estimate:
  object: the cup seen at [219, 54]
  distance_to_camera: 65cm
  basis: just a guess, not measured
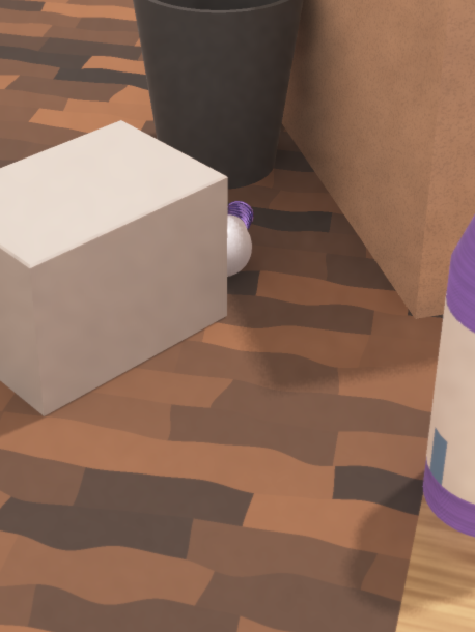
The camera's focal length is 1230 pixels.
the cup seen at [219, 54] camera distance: 56.2cm
